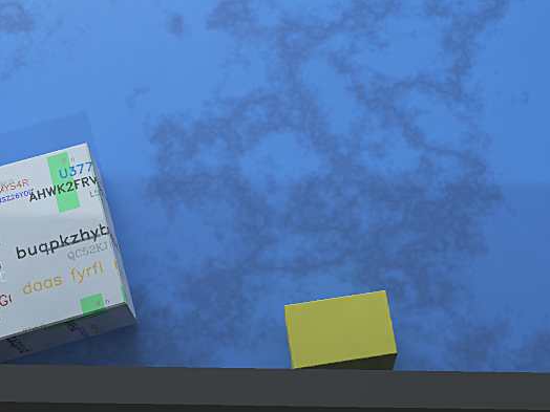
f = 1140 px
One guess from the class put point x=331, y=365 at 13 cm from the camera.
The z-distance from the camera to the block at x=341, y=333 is 45.9 cm.
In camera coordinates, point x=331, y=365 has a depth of 45.8 cm.
